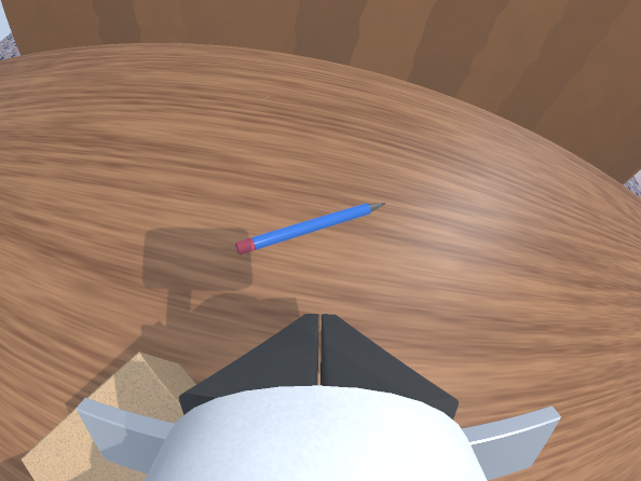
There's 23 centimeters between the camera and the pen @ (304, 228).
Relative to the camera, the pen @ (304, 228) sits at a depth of 23 centimeters.
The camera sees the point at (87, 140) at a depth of 24 centimeters.
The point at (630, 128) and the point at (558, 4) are 38 centimeters apart.
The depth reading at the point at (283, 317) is 21 centimeters.
